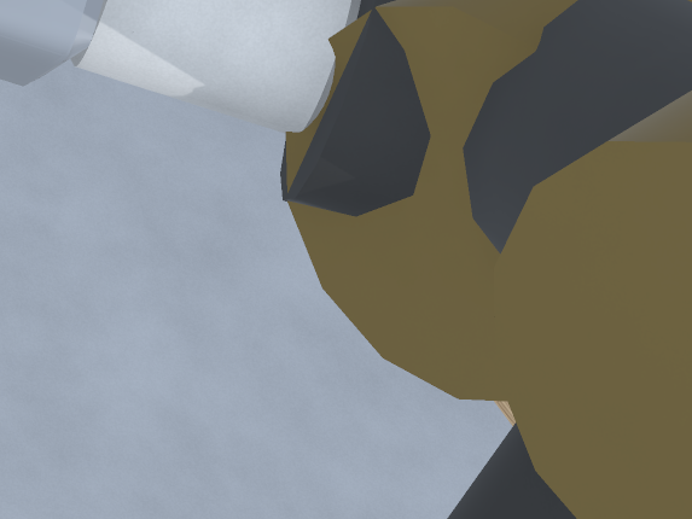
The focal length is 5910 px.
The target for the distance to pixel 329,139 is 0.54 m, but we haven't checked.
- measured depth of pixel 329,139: 1.51 m.
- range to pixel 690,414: 1.27 m.
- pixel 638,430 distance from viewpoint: 1.28 m.
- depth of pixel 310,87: 1.52 m.
